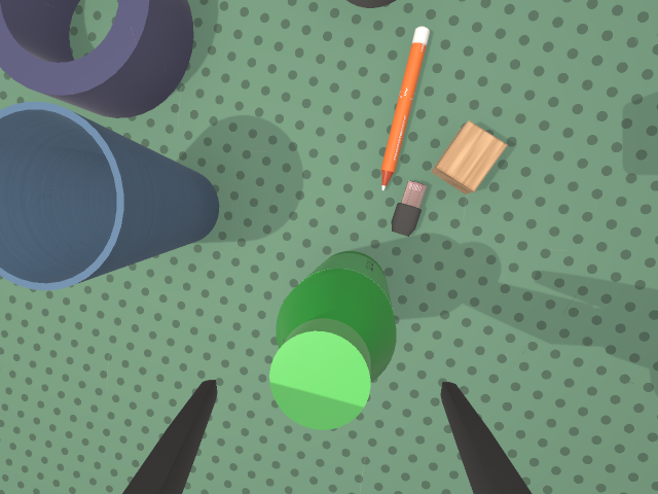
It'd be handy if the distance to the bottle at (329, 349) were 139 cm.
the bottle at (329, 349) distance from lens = 10.3 cm
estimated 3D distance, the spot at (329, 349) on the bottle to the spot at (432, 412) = 17.9 cm
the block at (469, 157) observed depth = 20.5 cm
